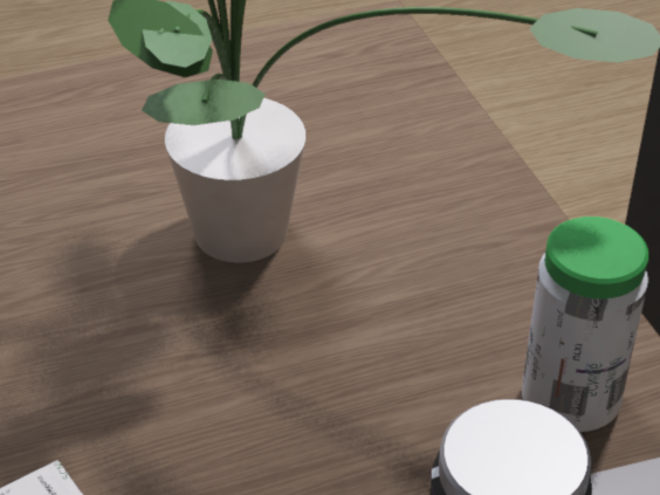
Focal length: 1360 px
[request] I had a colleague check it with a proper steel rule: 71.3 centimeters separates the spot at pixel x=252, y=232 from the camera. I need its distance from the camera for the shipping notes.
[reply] The camera is 71.3 centimeters from the spot at pixel x=252, y=232.
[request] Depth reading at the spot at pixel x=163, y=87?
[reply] 85.3 centimeters from the camera.
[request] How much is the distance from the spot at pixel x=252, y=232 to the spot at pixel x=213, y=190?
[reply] I get 3.7 centimeters.
